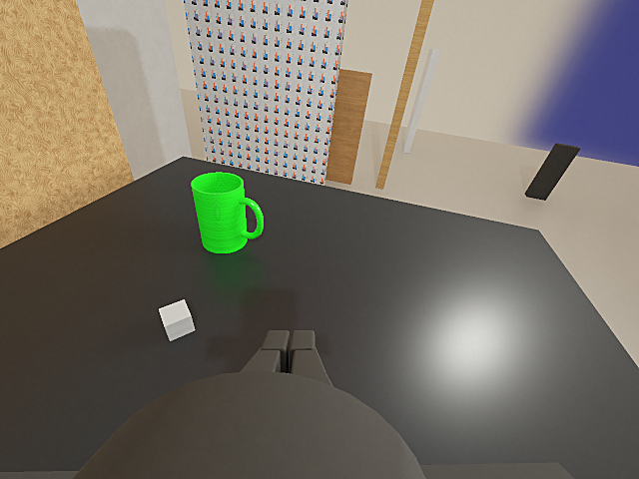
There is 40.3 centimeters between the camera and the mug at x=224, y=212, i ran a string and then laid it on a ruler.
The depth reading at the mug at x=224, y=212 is 40.3 centimeters.
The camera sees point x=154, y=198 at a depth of 55.9 centimeters.
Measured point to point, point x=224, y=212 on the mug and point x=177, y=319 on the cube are 16.2 centimeters apart.
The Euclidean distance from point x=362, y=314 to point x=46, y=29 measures 83.3 centimeters.
